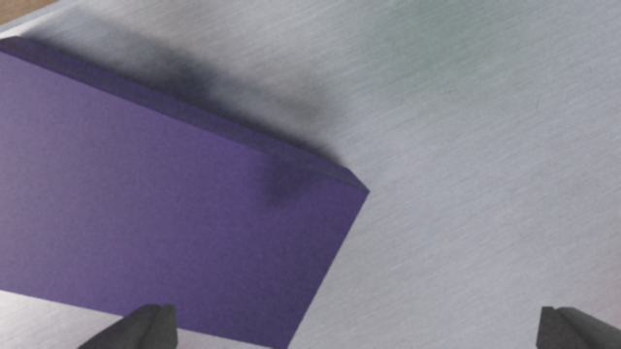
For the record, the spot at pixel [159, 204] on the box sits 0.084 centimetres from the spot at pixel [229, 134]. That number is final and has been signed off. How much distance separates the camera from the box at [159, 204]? 13.3 centimetres
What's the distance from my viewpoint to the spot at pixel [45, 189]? 12.3 centimetres
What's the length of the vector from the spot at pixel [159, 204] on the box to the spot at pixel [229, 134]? Roughly 2.9 centimetres. The 0.084 centimetres figure must have the wrong number or unit.
